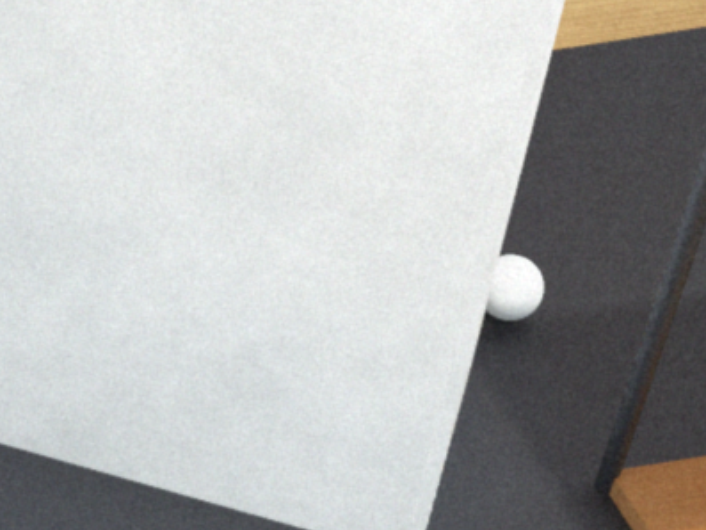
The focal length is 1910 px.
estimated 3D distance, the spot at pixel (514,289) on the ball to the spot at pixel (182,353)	29 centimeters
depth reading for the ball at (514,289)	125.5 centimeters
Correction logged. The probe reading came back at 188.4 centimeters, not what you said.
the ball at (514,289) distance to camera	188.4 centimeters
